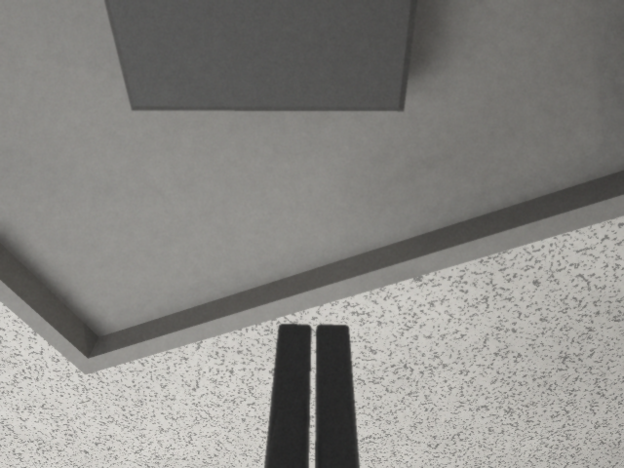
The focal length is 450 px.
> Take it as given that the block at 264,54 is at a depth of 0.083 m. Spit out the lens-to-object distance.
The camera is 0.083 m from the block at 264,54.
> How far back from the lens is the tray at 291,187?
That's 0.117 m.
